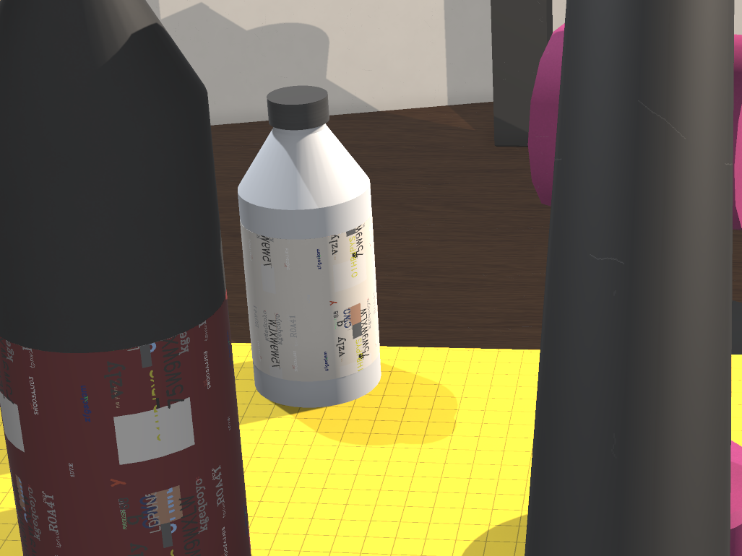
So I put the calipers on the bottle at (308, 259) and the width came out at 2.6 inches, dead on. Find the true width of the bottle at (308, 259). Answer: You said it's 2.6 inches.
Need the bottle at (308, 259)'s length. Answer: 6.5 inches end to end.
